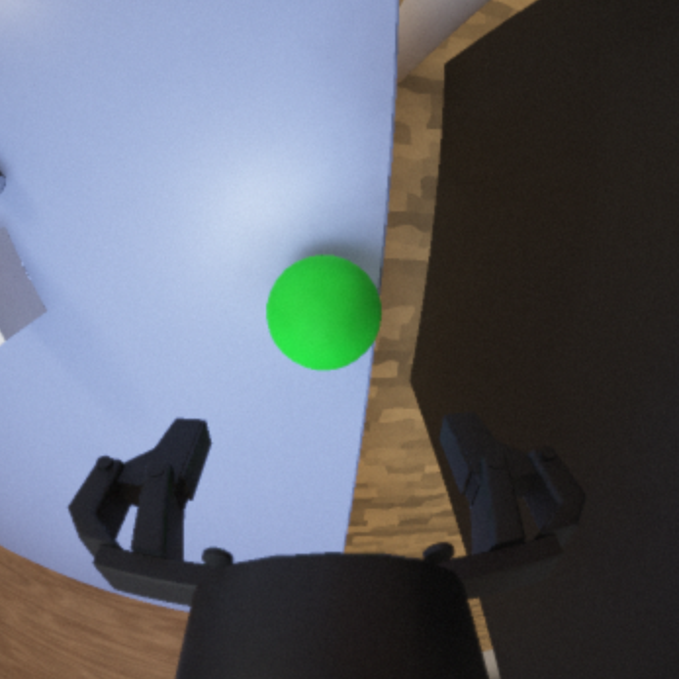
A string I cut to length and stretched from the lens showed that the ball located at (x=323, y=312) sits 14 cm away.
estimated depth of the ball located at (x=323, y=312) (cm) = 14
